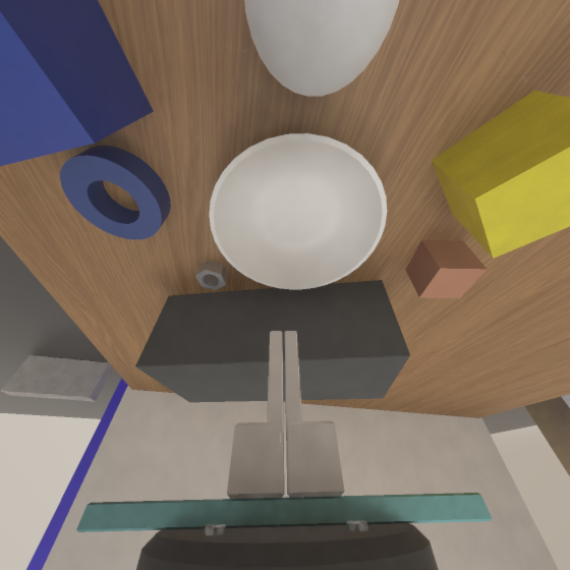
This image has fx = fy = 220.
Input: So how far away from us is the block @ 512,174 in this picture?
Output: 4.2 inches
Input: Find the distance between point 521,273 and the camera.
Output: 8.9 inches
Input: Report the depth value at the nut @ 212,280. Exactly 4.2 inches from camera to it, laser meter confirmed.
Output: 4.2 inches
